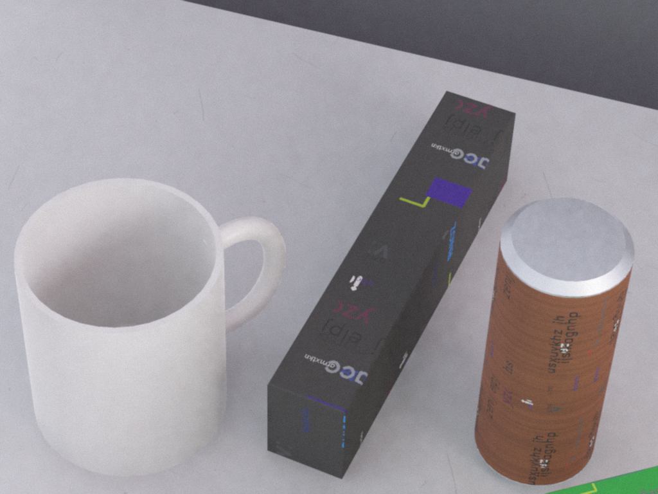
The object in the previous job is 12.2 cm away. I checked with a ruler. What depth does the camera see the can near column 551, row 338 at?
Somewhere near 77 cm.
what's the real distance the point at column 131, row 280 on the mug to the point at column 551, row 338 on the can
approx 20.8 cm
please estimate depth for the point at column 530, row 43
About 106.3 cm from the camera.
